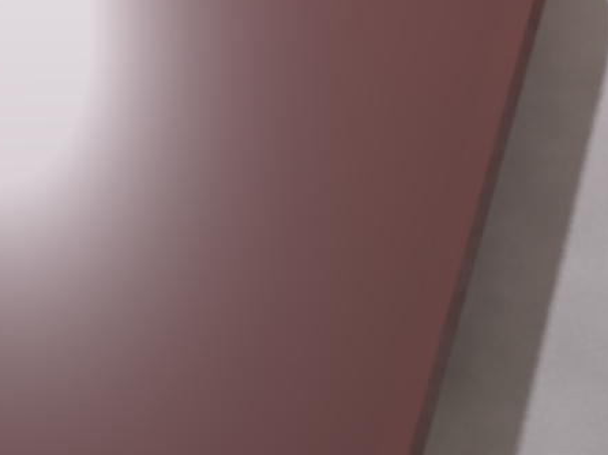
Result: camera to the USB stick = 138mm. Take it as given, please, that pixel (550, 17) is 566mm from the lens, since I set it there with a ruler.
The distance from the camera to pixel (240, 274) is 498mm.
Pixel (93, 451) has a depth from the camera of 464mm.
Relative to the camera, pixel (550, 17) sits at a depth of 566mm.
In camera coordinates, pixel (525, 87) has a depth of 548mm.
